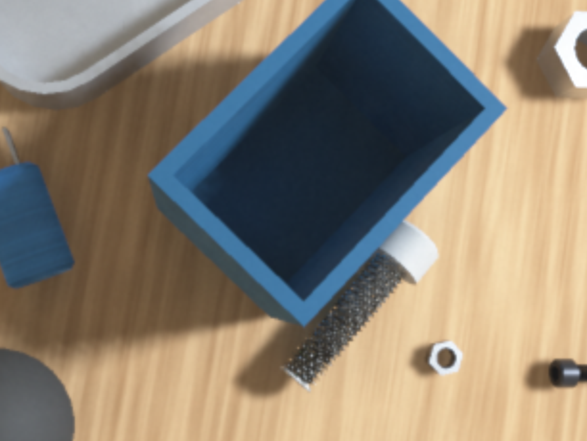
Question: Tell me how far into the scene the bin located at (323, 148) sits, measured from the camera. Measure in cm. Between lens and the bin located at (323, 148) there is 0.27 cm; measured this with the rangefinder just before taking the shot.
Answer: 0.27 cm can't be right. It looks like about 30.4 cm.

